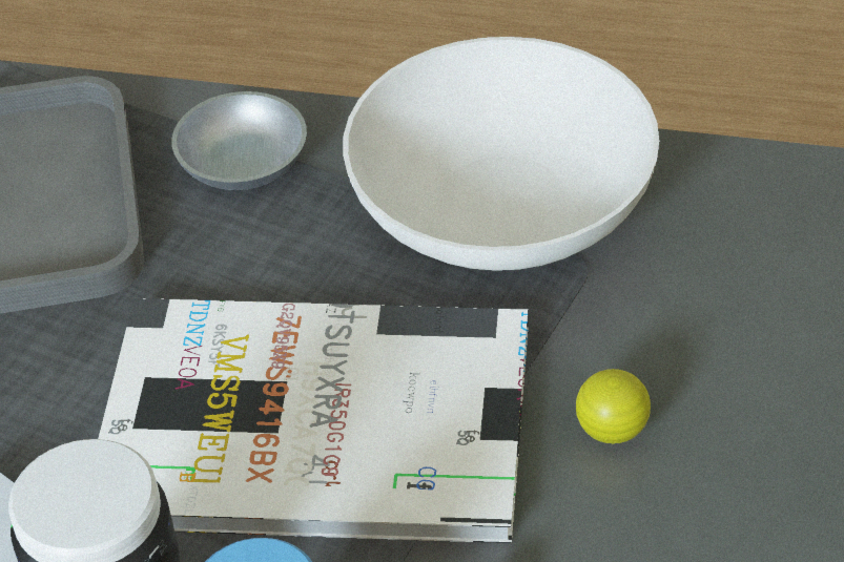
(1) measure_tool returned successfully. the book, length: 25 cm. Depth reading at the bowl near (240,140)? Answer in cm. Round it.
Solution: 144 cm
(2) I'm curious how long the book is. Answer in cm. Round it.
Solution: 25 cm
